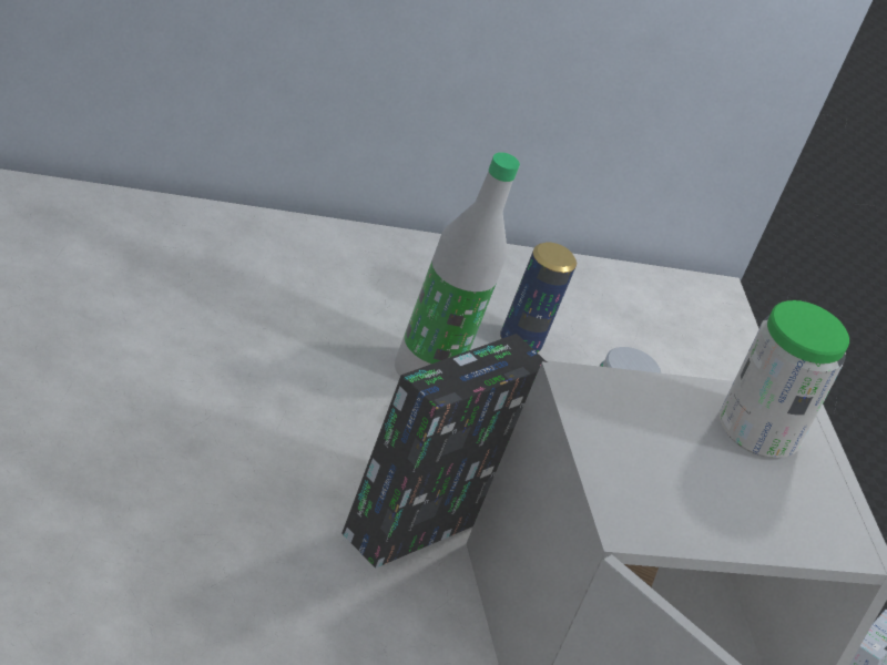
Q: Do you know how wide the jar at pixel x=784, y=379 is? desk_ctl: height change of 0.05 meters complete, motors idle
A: Maybe 0.09 meters.
